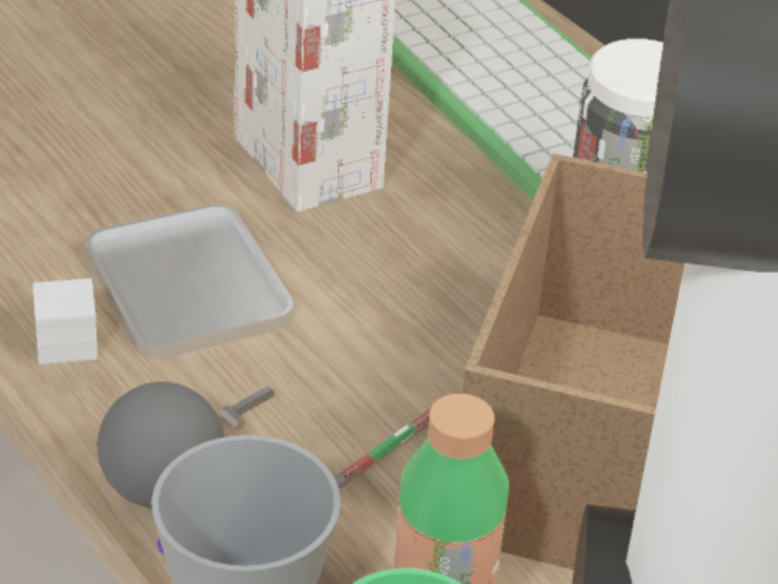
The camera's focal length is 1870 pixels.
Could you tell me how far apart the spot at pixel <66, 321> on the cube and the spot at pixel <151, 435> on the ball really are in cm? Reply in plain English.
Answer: In the real scene, the spot at pixel <66, 321> on the cube and the spot at pixel <151, 435> on the ball are separated by 13.9 cm, point to point.
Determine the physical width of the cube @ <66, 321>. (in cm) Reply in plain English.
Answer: The cube @ <66, 321> measures 3.3 cm across.
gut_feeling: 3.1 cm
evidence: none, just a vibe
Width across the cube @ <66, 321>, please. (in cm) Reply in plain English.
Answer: The cube @ <66, 321> measures 3.3 cm across.
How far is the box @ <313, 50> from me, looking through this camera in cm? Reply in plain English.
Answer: Measured from the camera, the box @ <313, 50> is 114.8 cm away.
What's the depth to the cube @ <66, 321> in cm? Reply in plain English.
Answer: The camera is separated from the cube @ <66, 321> by 106.7 cm.
